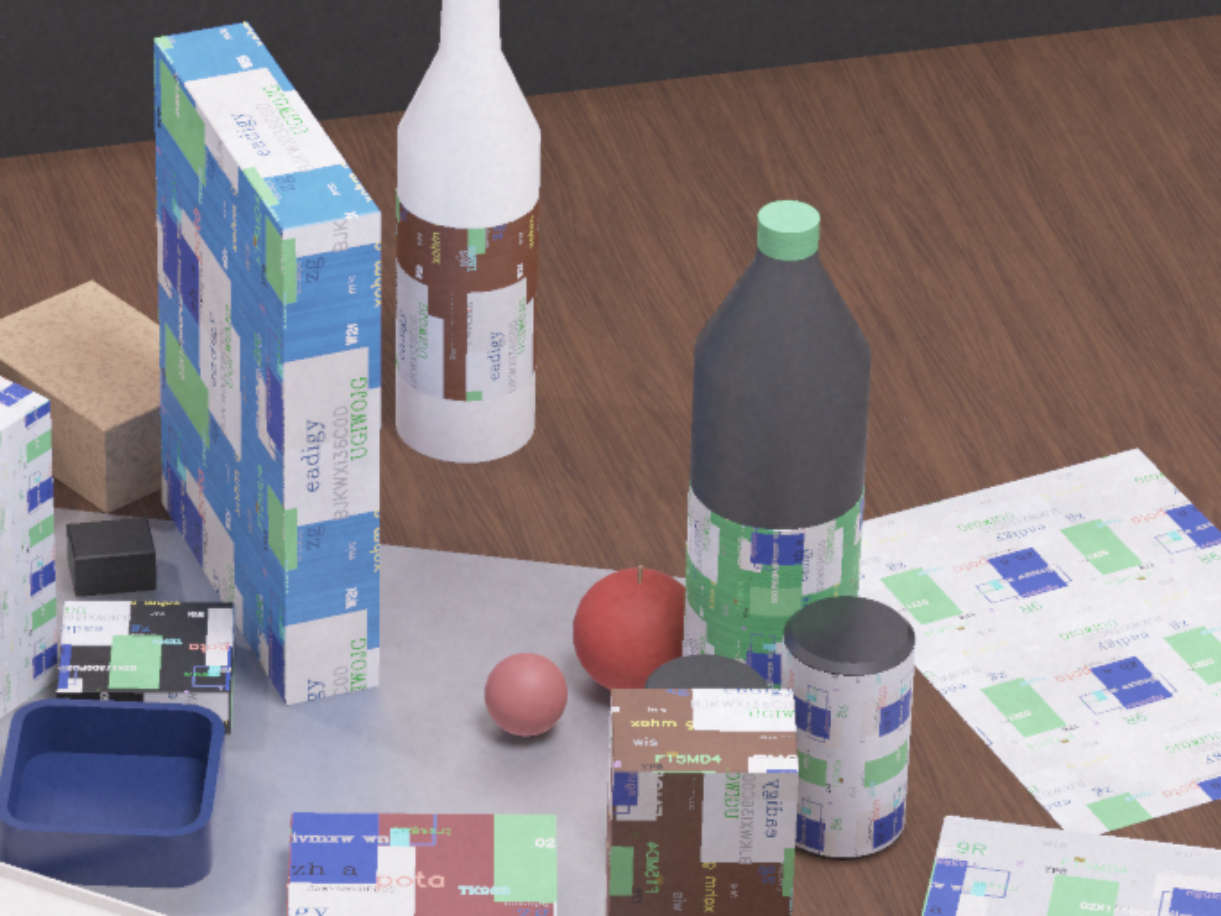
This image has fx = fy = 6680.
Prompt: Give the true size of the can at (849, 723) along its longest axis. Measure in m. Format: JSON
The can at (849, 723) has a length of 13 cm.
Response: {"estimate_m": 0.13}

